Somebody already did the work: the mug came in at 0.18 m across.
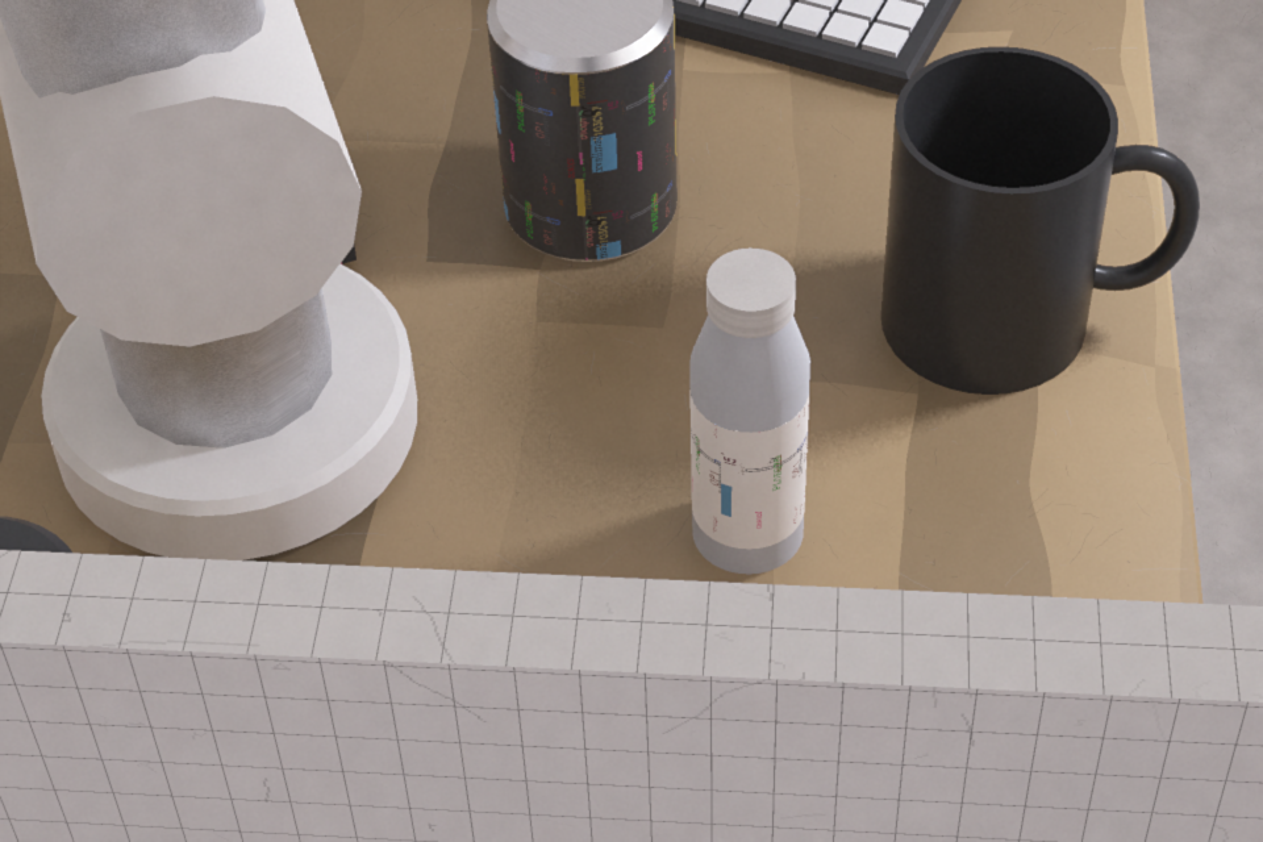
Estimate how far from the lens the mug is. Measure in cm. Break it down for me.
Real span ≈ 18.0 cm (your figure)
Edge pixels: (883, 331), (1112, 101)
Apparent span = √((1112 - 883)² + (331 - 101)²) = 325 px
Focal length ≈ 2420 px
Distance from the camera = focal length · real span / apparent span = 2420 · 18.0 / 325 = 134.0 cm
